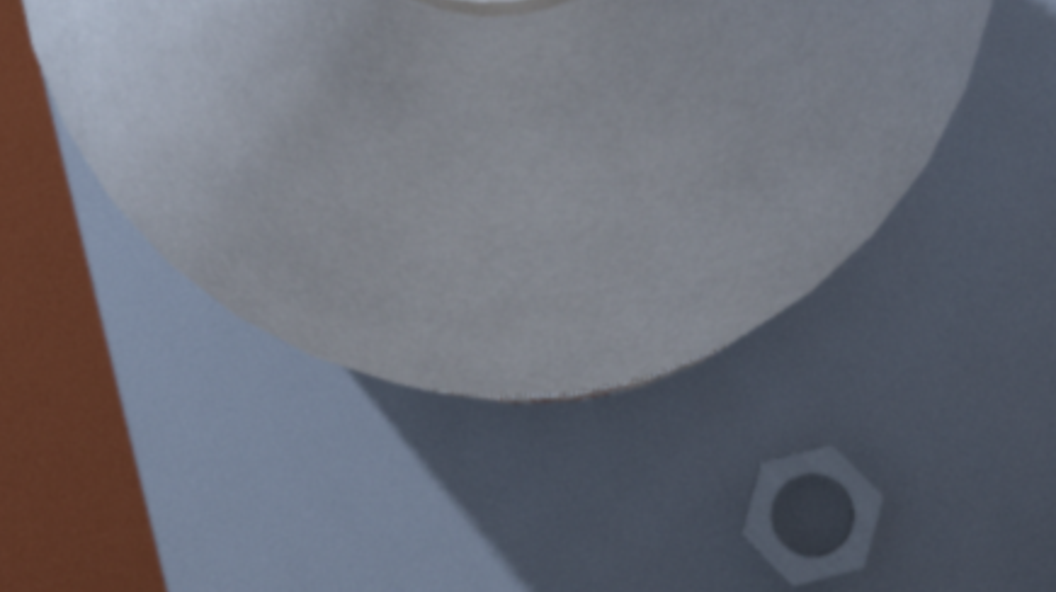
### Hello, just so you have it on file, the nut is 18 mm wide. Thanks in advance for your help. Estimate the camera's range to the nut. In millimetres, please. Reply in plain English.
Seen from the camera, the nut lies at a depth of 713 mm.

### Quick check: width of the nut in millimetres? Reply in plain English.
The width across the nut works out to 18 mm.

